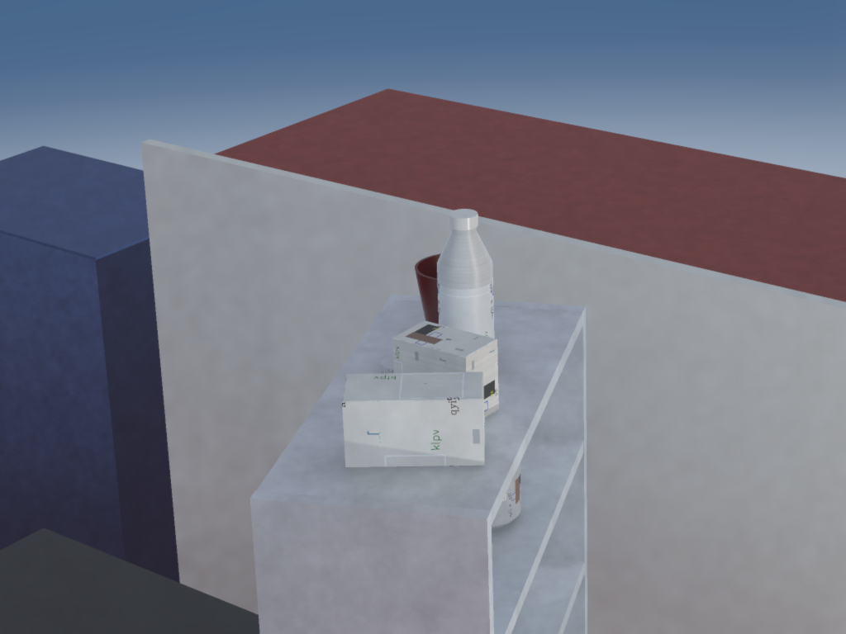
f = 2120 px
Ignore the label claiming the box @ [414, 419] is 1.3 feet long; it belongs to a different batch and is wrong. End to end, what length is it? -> Approx. 0.4 feet.
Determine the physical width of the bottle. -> Approx. 0.2 feet.
